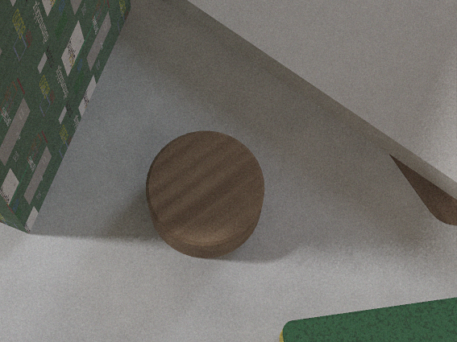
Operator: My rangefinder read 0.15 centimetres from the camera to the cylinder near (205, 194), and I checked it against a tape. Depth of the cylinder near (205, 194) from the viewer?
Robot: 0.15 centimetres can't be right. It looks like about 40.4 centimetres.
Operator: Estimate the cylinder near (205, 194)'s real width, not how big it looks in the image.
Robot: My estimate is 4 centimetres.
